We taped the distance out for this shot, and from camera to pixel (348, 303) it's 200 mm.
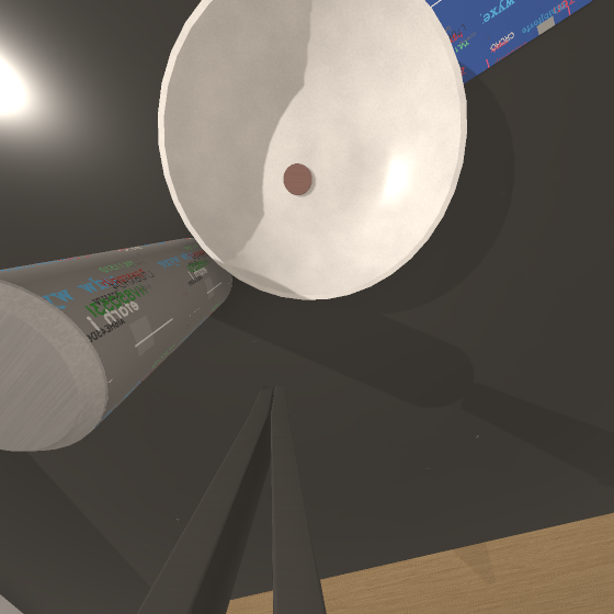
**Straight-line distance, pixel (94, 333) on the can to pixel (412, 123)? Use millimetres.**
176mm.

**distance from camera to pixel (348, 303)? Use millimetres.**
200mm.

